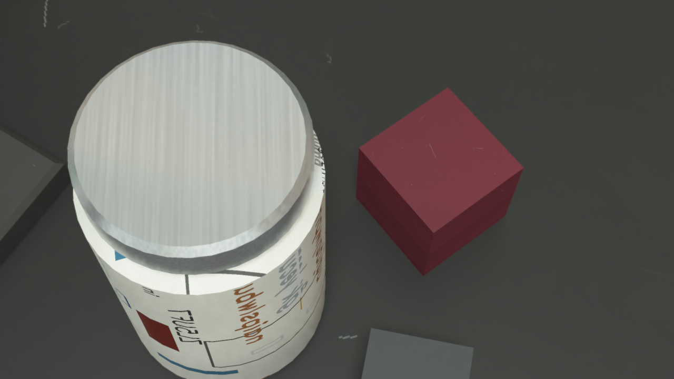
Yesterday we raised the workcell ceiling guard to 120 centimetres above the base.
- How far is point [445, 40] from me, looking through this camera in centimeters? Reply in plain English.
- Around 39.9 centimetres.
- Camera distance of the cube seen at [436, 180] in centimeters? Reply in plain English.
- It's 33.1 centimetres away.
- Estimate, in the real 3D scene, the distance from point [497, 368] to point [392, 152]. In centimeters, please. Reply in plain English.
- It comes to 8 centimetres.
